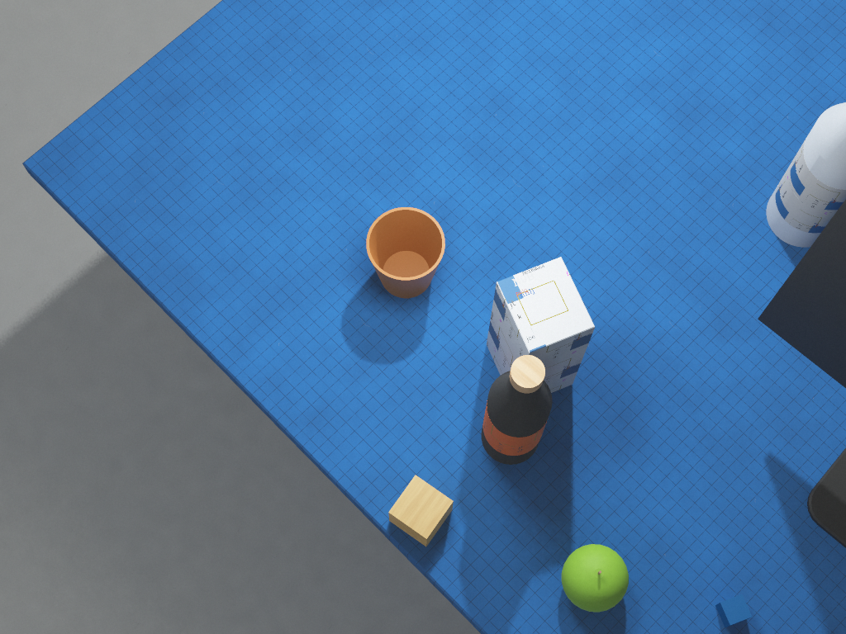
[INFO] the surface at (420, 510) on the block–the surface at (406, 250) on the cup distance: 0.29 meters
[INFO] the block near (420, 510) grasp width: 0.05 meters
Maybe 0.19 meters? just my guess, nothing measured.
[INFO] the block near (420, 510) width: 0.05 meters
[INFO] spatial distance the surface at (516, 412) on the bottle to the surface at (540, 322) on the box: 0.08 meters
